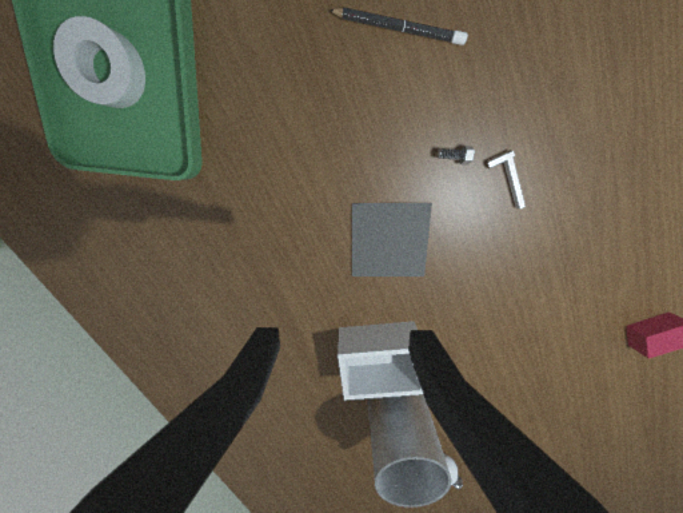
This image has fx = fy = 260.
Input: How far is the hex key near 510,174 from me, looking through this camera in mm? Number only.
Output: 271
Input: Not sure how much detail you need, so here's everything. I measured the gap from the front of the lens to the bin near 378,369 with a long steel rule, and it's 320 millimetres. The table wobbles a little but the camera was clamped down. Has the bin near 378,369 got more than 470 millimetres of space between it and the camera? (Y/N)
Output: N
